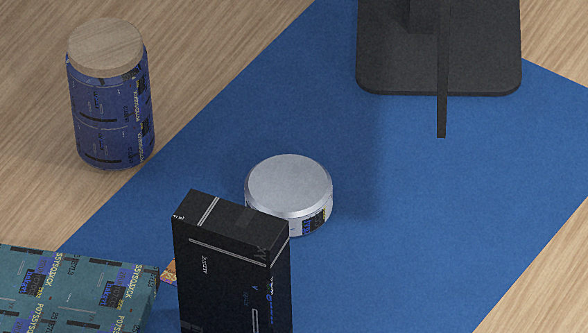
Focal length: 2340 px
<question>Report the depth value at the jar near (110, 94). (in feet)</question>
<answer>It's 7.3 feet away.</answer>
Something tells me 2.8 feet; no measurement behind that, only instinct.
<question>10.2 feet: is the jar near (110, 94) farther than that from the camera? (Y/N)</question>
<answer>N.</answer>
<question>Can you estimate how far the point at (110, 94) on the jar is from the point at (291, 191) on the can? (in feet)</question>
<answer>I get 0.6 feet.</answer>
